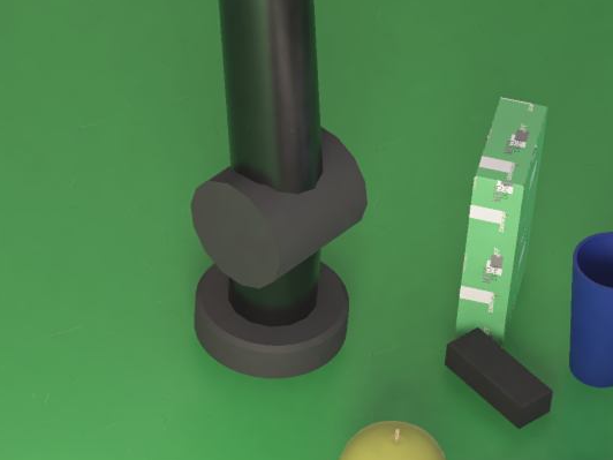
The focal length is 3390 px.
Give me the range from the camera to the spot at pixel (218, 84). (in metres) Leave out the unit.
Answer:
2.84
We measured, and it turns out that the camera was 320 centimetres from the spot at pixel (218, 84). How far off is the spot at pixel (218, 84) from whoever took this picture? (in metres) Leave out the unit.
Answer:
3.2
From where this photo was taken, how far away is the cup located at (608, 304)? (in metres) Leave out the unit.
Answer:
2.85
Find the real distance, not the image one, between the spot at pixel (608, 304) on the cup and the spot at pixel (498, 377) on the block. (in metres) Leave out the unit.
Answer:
0.12
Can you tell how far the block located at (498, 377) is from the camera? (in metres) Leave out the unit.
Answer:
2.89
